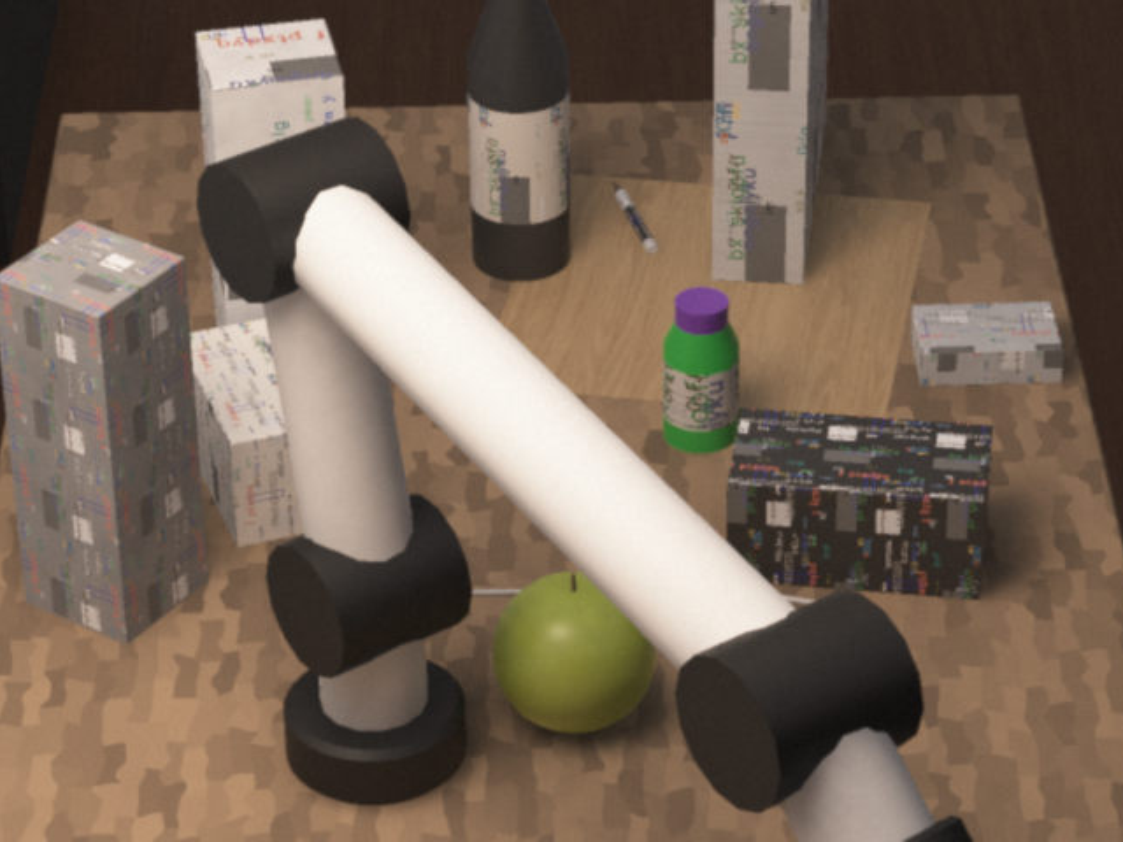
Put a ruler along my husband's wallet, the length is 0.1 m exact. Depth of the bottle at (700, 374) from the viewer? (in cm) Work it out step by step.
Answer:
Actual span ≈ 9.5 cm
Edges: (701, 288), (701, 453)
Apparent span = 453 - 288 = 165 px
Focal length ≈ 4000 px
Depth = focal length * actual span / apparent span = 4000 * 9.5 / 165 = 230.3 cm
